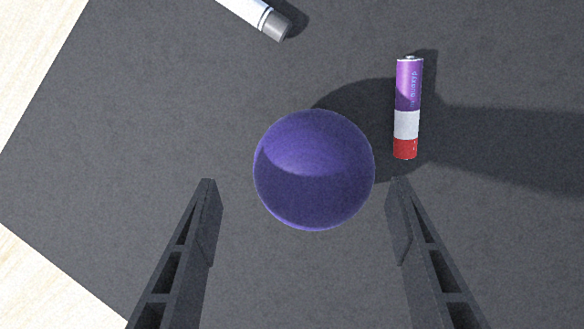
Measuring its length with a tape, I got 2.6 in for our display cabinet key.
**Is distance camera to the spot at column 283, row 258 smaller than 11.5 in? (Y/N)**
Y.

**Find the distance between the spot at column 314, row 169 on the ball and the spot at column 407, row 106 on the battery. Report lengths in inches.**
2.2 in.

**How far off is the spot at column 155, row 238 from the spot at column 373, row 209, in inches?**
5.4 in.

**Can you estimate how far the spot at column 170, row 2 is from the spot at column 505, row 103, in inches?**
6.2 in.

